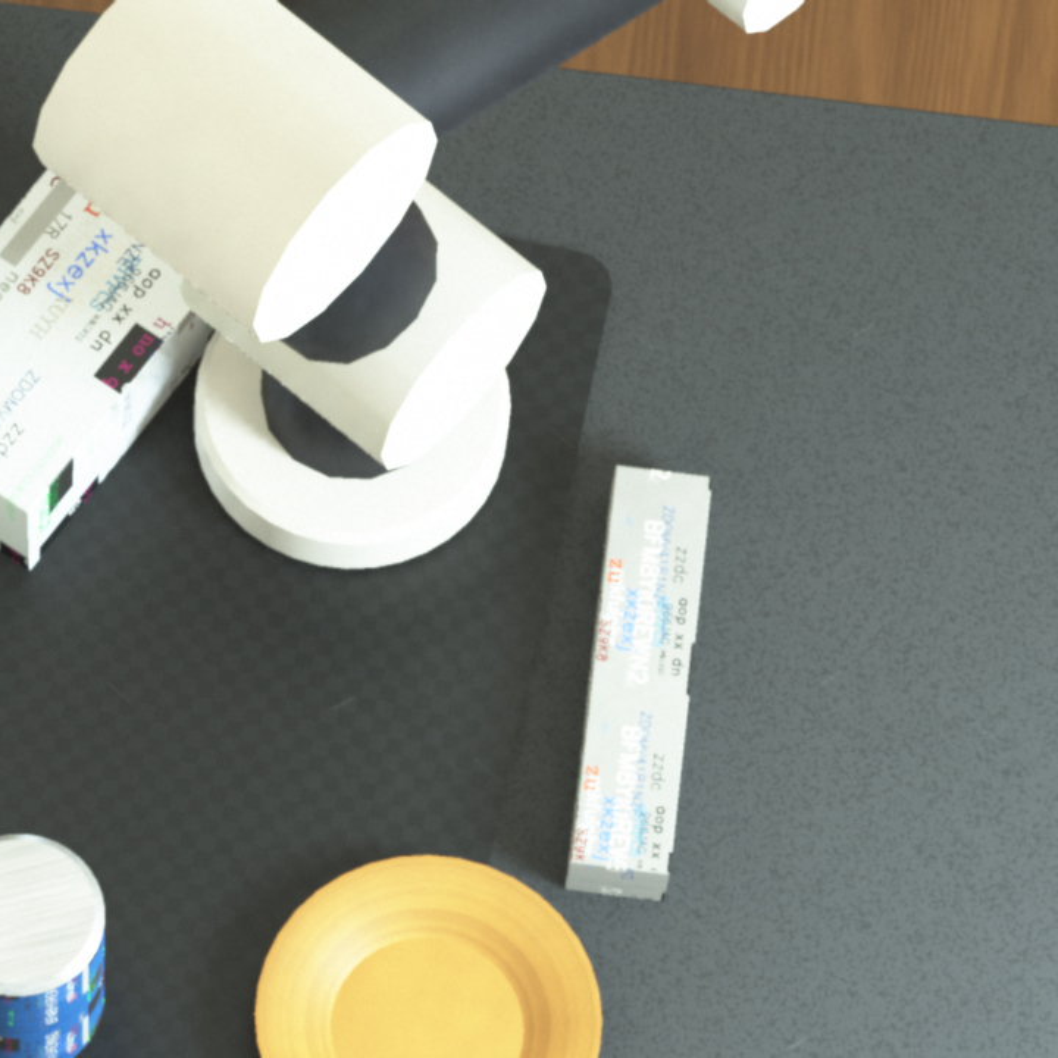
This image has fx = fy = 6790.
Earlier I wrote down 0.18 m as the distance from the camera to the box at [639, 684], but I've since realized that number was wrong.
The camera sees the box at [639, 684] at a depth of 3.04 m.
